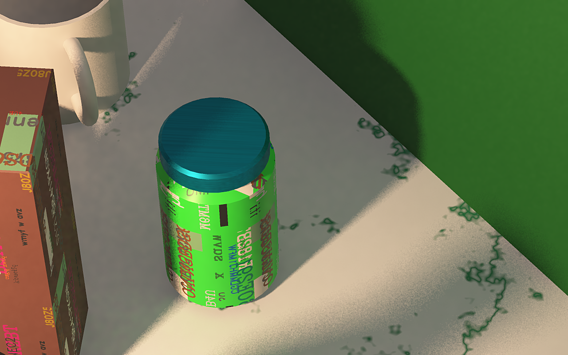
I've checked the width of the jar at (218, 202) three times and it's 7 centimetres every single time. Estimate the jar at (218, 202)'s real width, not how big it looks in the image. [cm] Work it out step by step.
True size = 7.0 cm (from the question)
There's nothing to calculate: the width is 7.0 cm.
